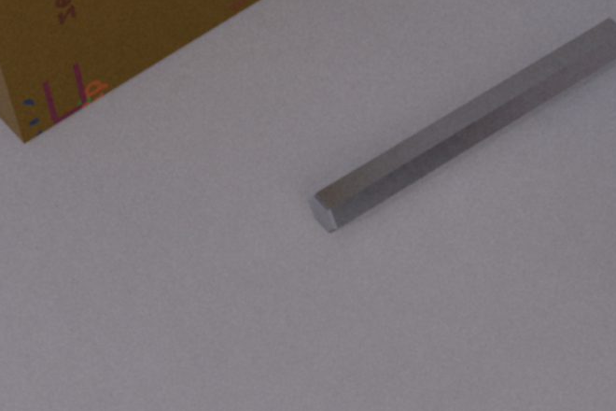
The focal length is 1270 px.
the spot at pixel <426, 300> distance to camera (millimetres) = 243
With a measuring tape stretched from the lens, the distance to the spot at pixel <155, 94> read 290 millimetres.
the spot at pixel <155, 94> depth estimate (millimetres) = 290
